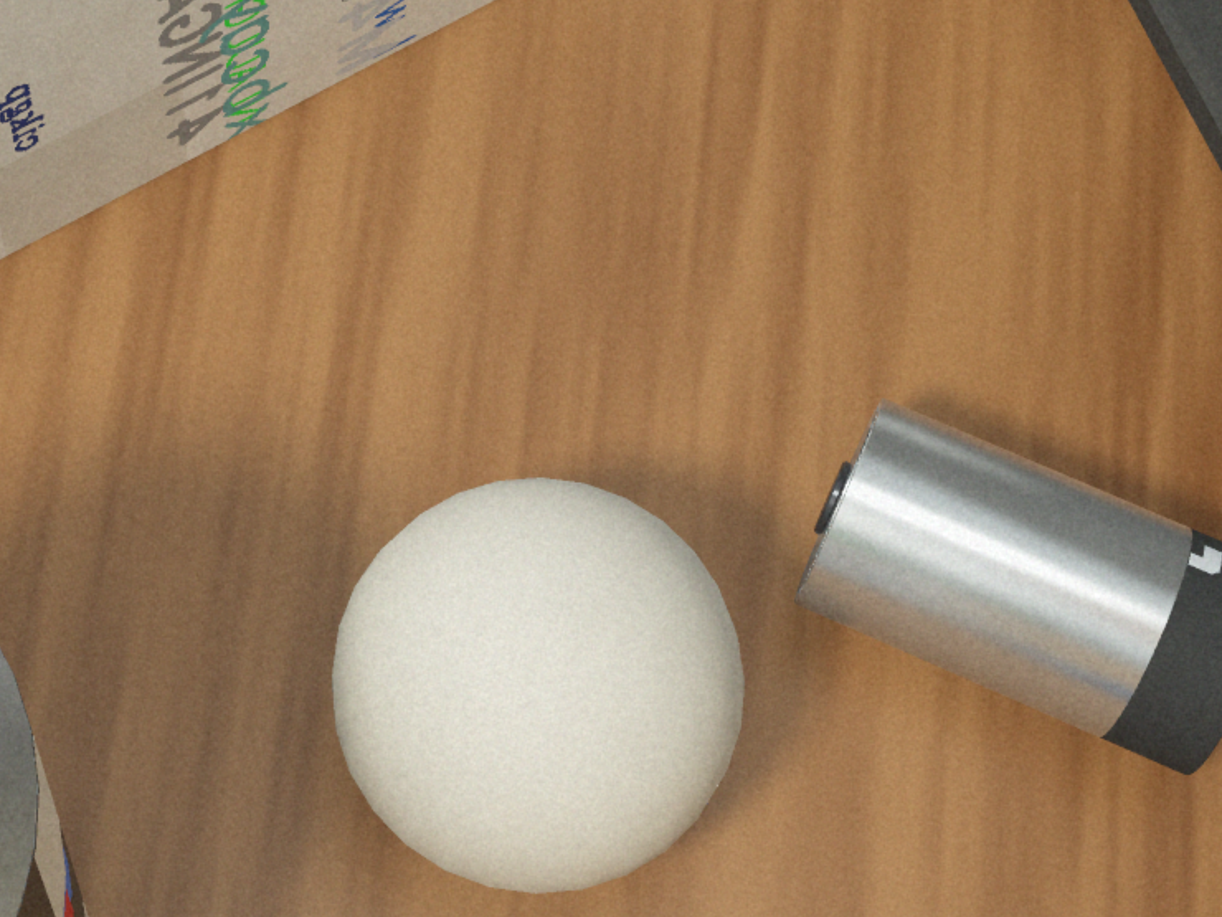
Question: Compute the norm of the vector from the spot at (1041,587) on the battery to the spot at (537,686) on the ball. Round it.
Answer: About 8 centimeters.

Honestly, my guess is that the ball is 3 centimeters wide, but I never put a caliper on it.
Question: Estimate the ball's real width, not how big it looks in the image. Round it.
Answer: About 5 centimeters.

